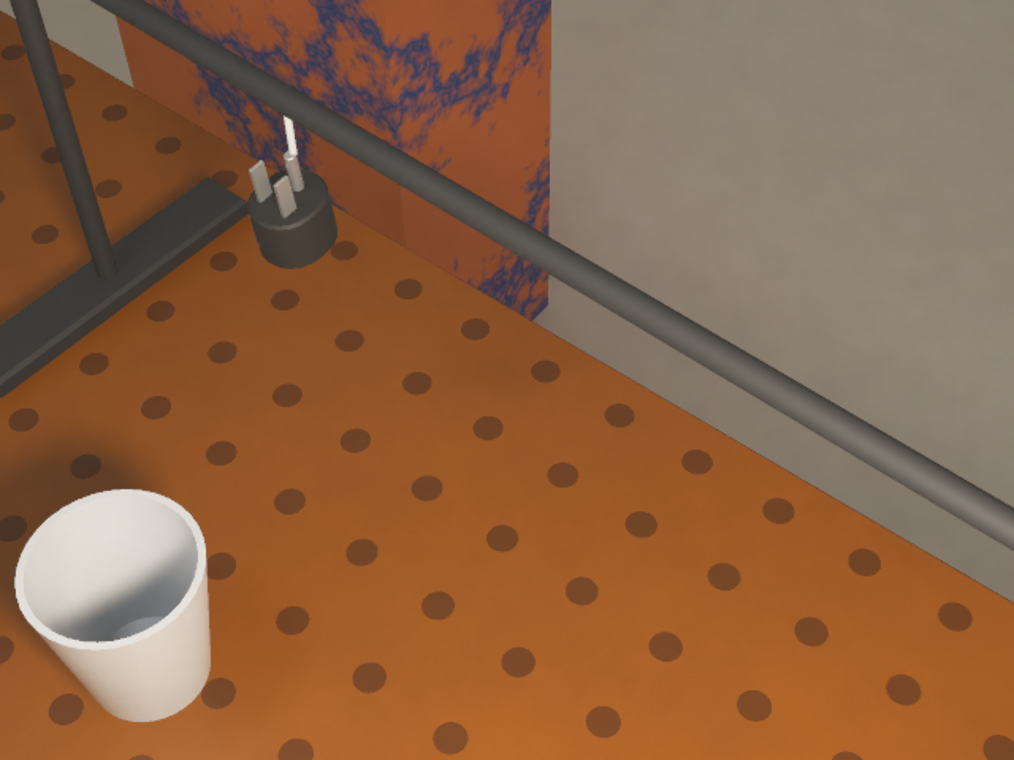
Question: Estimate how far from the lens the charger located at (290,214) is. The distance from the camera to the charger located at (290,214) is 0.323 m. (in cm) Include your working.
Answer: Depth = 32.3 cm, as given
No estimate is needed, so the answer is 32.3 cm.
